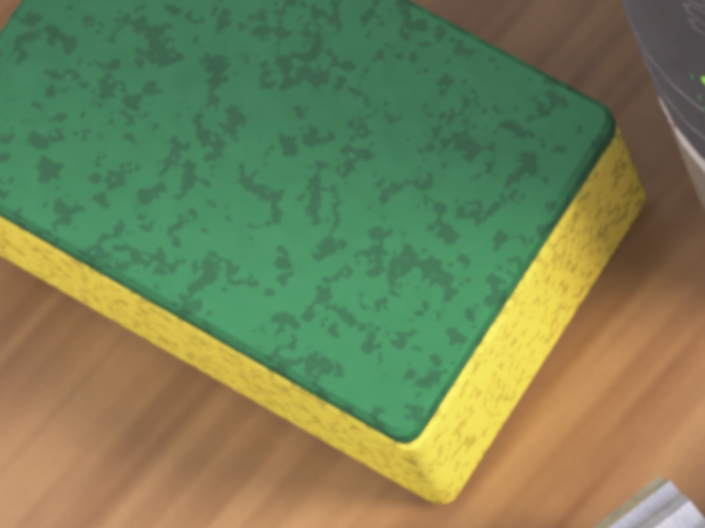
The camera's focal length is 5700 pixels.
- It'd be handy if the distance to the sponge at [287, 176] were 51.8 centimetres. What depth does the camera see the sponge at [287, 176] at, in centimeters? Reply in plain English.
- Roughly 91.3 centimetres from the viewpoint.
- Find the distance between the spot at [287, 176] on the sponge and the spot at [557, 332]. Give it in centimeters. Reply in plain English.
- I get 5.4 centimetres.
